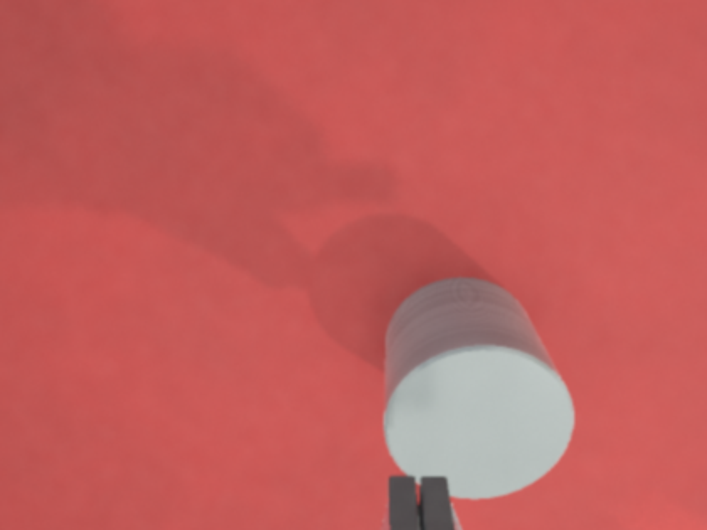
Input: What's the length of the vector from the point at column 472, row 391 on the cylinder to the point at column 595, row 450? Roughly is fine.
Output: 10 cm
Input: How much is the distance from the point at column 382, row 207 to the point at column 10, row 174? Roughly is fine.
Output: 12 cm
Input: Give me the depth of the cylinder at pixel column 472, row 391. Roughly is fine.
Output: 14 cm
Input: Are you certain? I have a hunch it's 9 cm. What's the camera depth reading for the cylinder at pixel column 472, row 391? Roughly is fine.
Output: 14 cm
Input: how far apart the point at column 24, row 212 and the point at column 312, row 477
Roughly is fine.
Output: 15 cm
